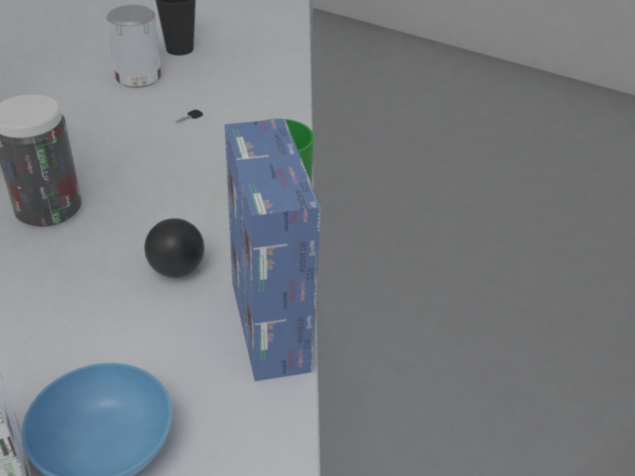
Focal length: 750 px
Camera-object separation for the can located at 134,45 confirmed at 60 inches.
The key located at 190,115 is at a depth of 59 inches.
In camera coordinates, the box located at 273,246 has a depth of 33 inches.
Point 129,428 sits 36 inches from the camera.
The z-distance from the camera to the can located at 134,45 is 60 inches.
